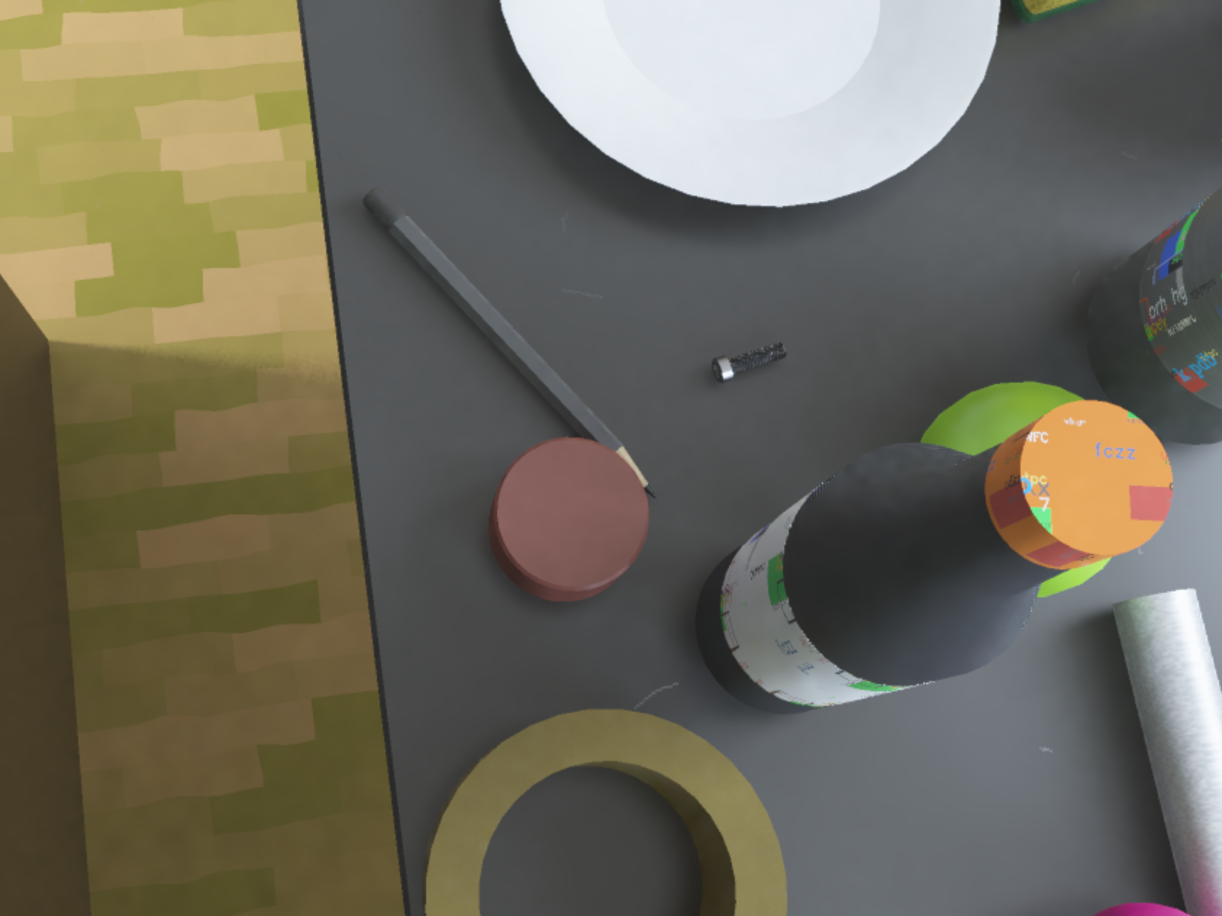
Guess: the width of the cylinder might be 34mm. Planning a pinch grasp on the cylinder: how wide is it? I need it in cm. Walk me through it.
Distance ≈ 47.8 cm
Endpoints: (508, 576), (624, 461)
Size in pixels = √((624 − 508)² + (576 − 461)²) = 163 px
Focal length ≈ 1470 px
True size = distance × size in pixels / focal length = 47.8 × 163 / 1470 = 5.3 cm
